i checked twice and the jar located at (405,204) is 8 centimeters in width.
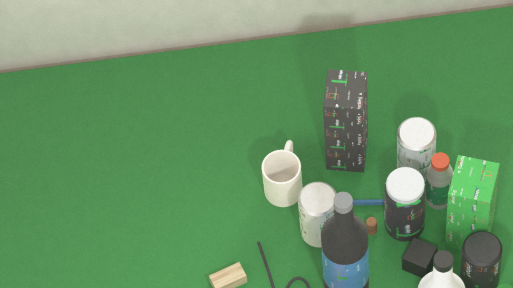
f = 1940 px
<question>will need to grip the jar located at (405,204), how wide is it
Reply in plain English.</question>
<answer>The width of the jar located at (405,204) is 8 centimeters.</answer>
